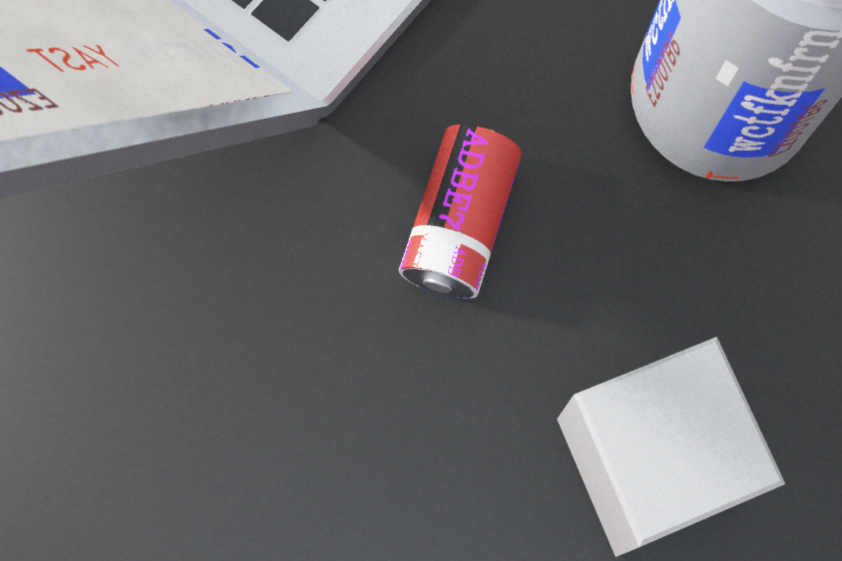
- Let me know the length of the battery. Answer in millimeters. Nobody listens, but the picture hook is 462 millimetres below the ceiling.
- 54 millimetres.
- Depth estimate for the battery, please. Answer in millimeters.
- 409 millimetres.
